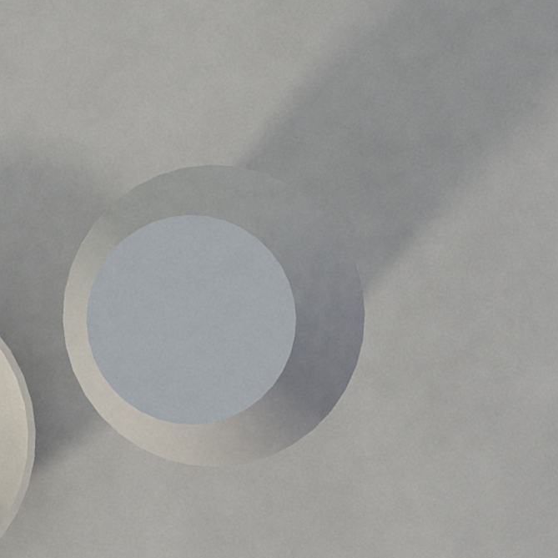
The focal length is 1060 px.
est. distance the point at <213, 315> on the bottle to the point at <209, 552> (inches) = 13
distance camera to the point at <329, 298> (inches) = 10
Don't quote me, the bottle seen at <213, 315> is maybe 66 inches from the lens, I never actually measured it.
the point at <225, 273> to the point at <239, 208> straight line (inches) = 3
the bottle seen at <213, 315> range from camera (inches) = 6
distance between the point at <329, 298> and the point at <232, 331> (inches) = 4
